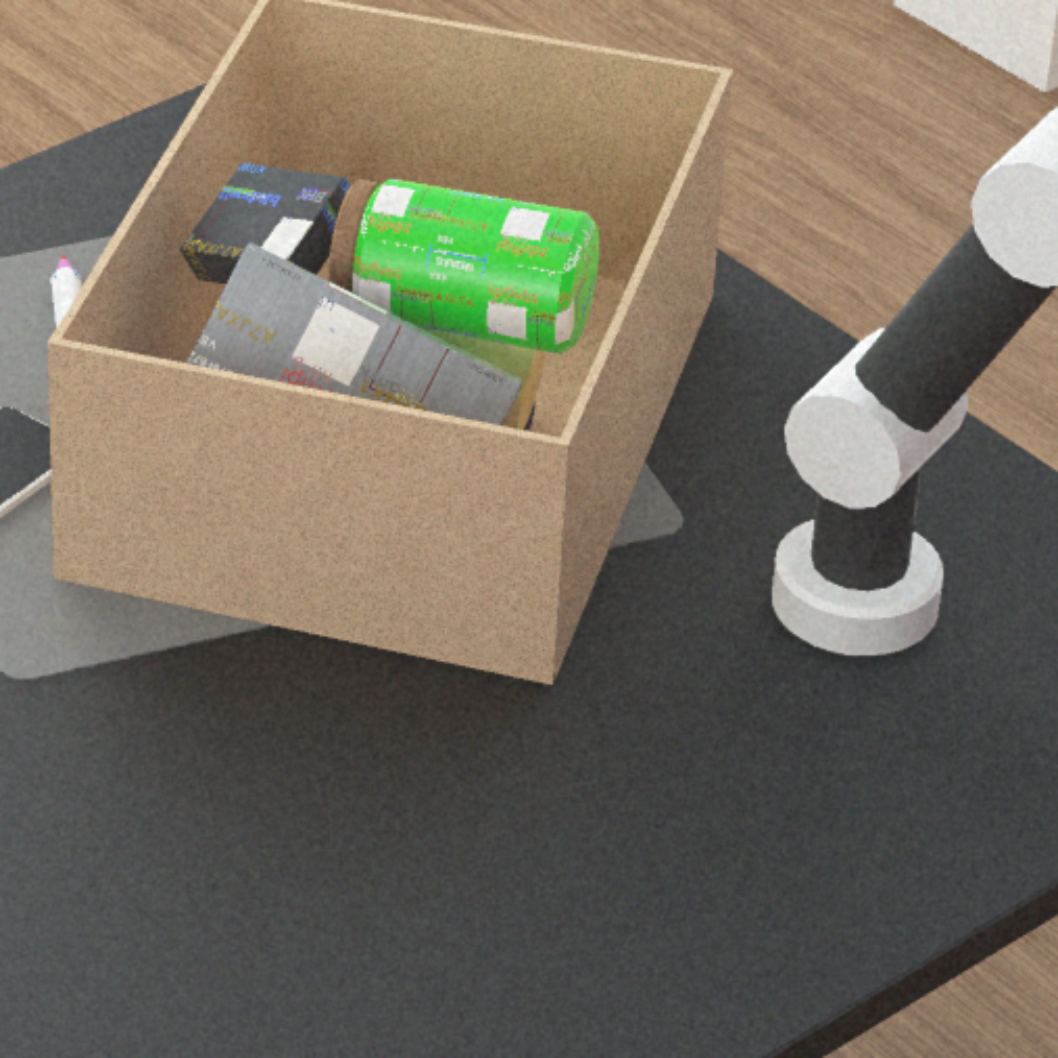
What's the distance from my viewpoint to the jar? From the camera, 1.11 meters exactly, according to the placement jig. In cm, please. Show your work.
Depth ~ 111.0 cm (given)
Answer: 111.0 cm
